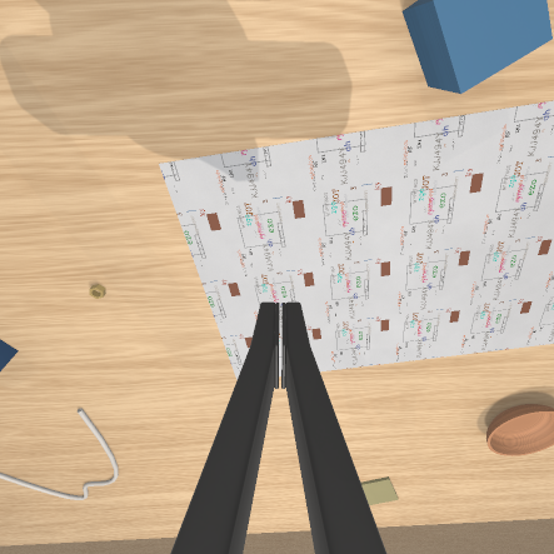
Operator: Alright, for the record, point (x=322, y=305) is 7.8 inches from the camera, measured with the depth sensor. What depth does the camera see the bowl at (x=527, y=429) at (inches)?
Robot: Roughly 10.6 inches
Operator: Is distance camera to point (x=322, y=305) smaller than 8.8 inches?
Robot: Yes
